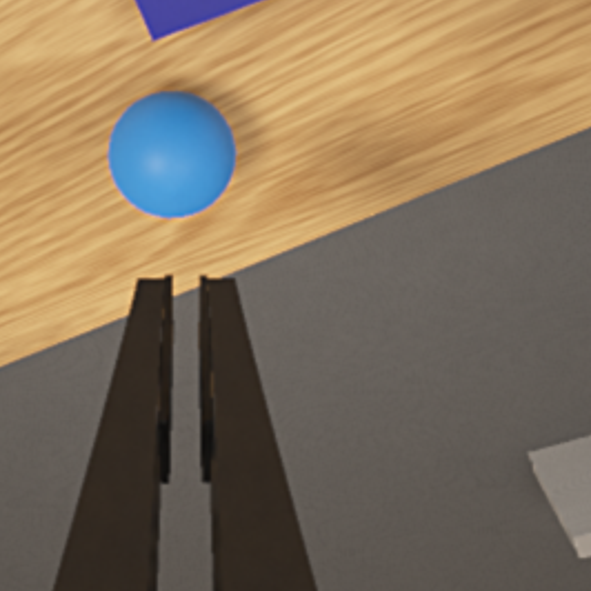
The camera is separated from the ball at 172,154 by 6.1 inches.
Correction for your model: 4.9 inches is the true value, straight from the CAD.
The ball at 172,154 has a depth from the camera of 4.9 inches.
